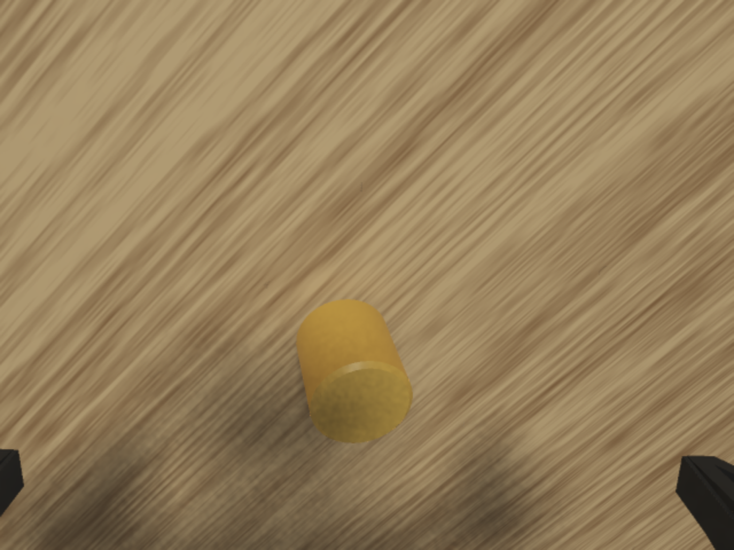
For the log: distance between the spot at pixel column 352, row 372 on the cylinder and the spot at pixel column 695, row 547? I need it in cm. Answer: A straight line from the spot at pixel column 352, row 372 on the cylinder to the spot at pixel column 695, row 547 would be 22.4 centimetres long.
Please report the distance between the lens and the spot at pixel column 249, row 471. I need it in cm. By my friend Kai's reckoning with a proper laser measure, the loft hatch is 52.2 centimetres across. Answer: The distance from the camera to the spot at pixel column 249, row 471 is 23.3 centimetres.
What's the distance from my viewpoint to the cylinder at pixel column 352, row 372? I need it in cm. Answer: The scene depth at the cylinder at pixel column 352, row 372 is 17.8 centimetres.
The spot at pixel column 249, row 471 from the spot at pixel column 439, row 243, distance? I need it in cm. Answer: In the real scene, the spot at pixel column 249, row 471 and the spot at pixel column 439, row 243 are separated by 10.2 centimetres, point to point.
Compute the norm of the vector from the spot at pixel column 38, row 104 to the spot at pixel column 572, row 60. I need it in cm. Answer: Measured point to point, the spot at pixel column 38, row 104 and the spot at pixel column 572, row 60 are 13.5 centimetres apart.
